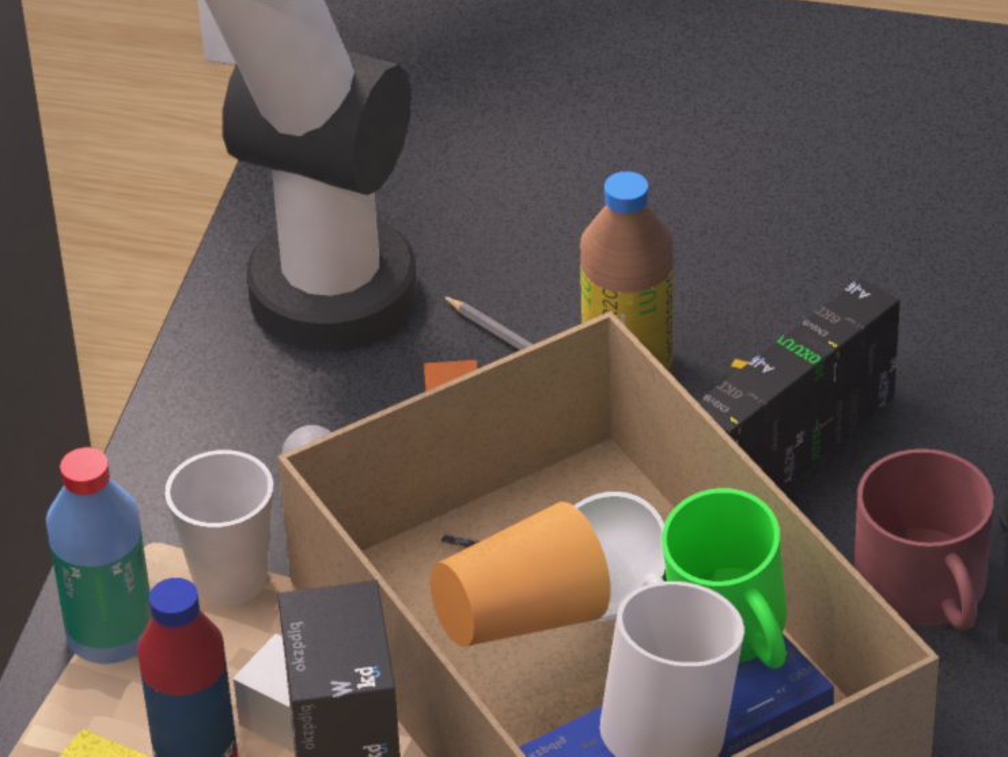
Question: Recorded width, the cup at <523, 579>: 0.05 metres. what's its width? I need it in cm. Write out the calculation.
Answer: Real size ≈ 5.0 cm (your figure)
So the width is 5.0 cm.
